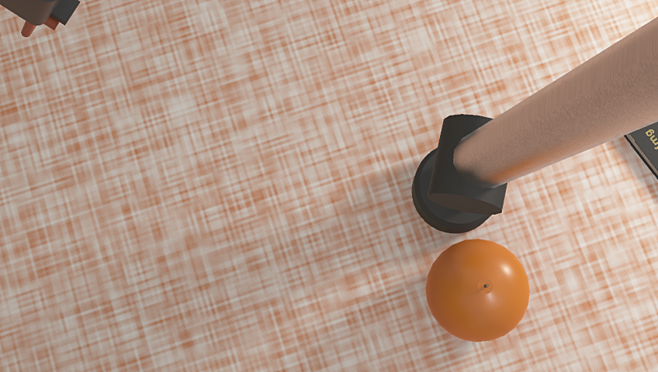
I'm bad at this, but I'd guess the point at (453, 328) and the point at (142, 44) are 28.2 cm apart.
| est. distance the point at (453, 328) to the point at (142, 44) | 37.9 cm. |
